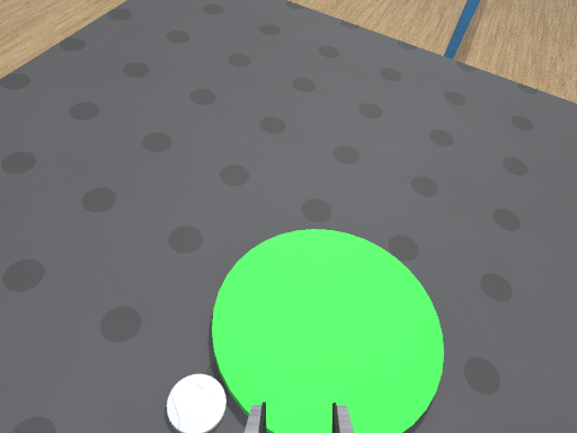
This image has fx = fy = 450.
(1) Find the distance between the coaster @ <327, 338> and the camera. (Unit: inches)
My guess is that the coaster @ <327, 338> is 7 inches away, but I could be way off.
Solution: Maybe 6.4 inches.
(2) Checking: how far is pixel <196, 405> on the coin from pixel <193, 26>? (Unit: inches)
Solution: The distance is about 9.1 inches.
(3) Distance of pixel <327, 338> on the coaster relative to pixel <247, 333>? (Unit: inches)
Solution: Looks like 1.1 inches.
